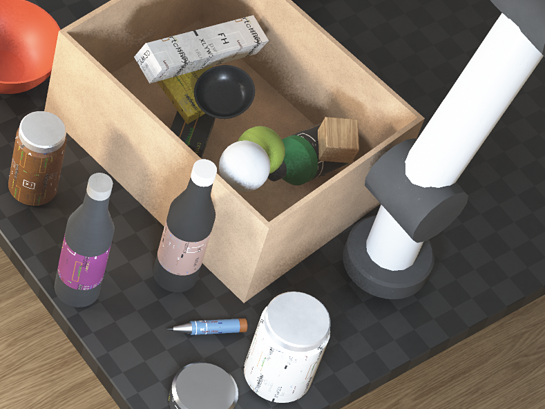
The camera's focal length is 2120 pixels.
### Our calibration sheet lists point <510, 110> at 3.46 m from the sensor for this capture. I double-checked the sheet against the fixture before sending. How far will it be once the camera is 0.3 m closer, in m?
That would be 3.16 m.

